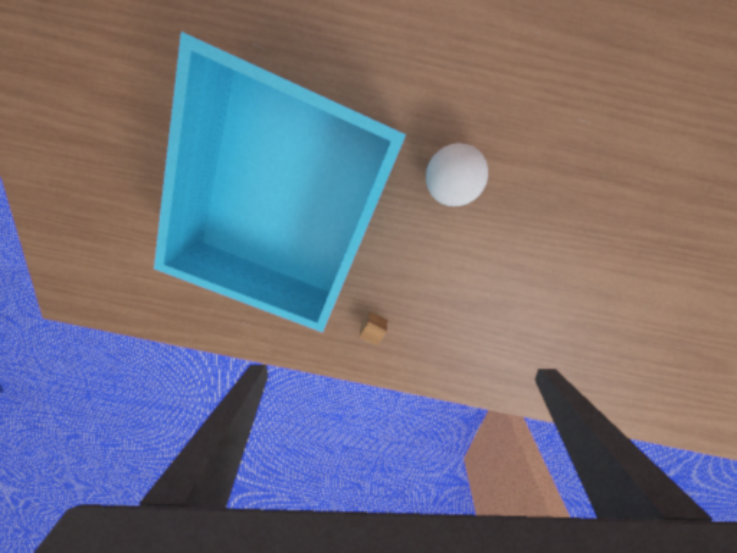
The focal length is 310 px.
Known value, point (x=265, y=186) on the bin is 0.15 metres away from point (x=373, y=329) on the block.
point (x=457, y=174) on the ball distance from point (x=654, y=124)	0.148 metres
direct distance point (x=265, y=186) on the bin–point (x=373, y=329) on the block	0.15 metres
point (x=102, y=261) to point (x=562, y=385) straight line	0.367 metres
